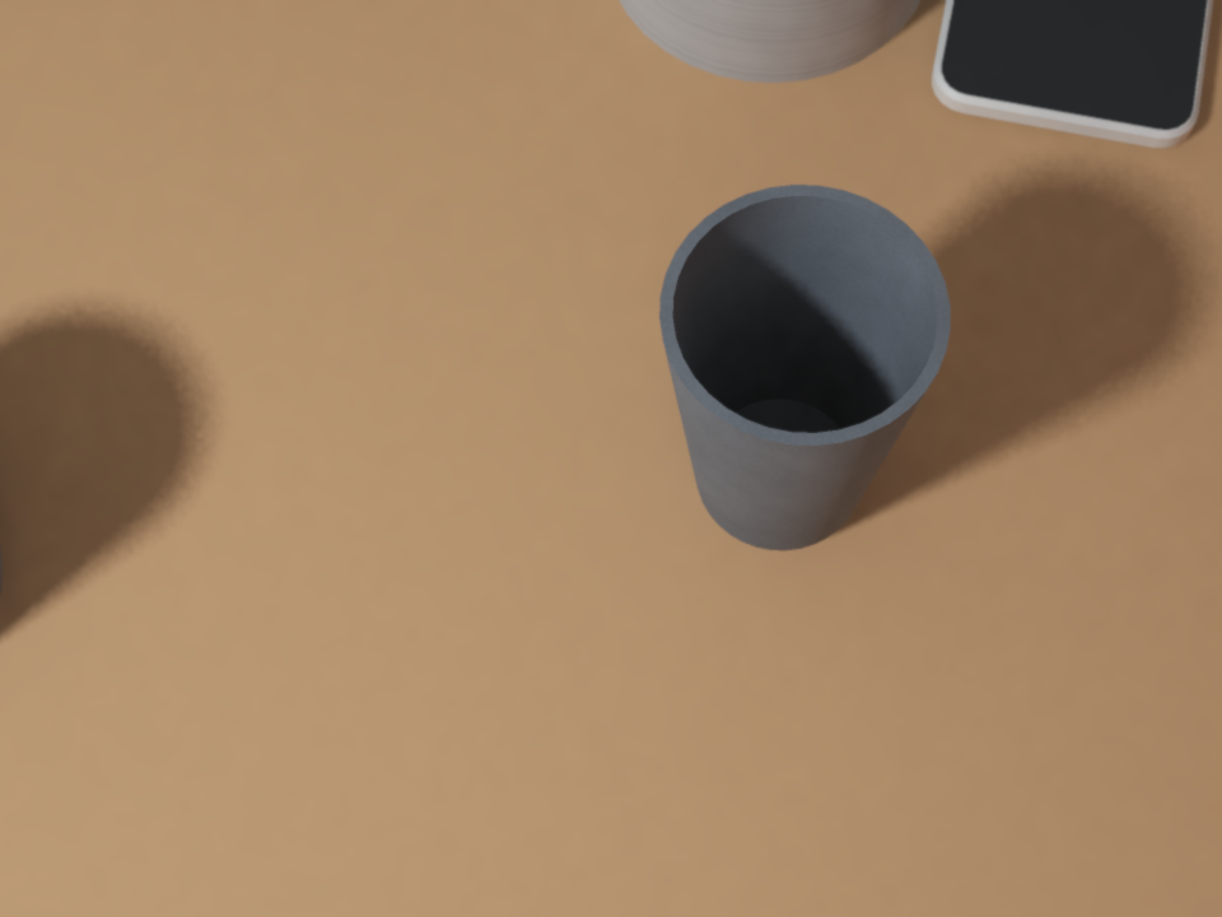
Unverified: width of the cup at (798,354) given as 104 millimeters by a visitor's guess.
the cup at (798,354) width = 63 millimeters
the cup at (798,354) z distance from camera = 490 millimeters
